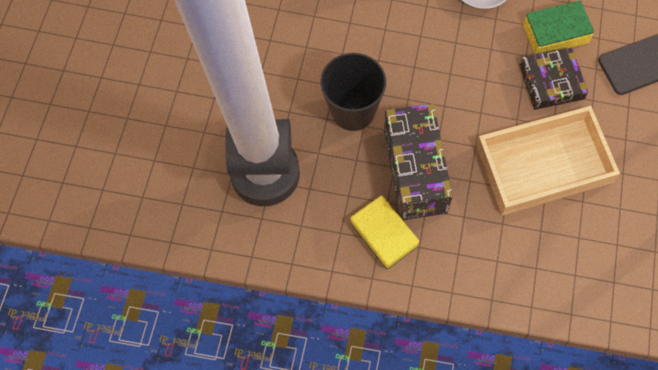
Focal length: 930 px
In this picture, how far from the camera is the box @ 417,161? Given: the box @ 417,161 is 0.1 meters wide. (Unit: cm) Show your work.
Actual span ≈ 10.0 cm (your figure)
Opposite edges: (390, 166), (445, 156)
Span in the image = √((445 - 390)² + (166 - 156)²) = 56 px
Depth = focal length × actual span / span in the image = 930 × 10.0 / 56 = 166.1 cm
